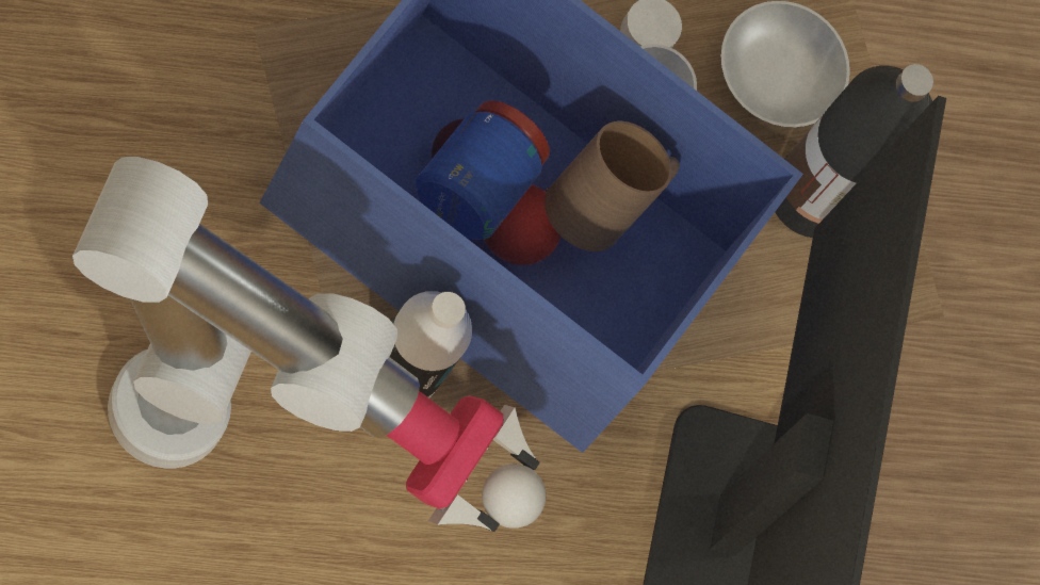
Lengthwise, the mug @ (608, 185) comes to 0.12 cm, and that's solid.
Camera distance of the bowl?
It's roughly 3.96 m from the lens.
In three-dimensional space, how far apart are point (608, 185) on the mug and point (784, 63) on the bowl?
I get 0.34 m.
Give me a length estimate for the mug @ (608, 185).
0.12 cm can't be right. It looks like about 0.12 m.
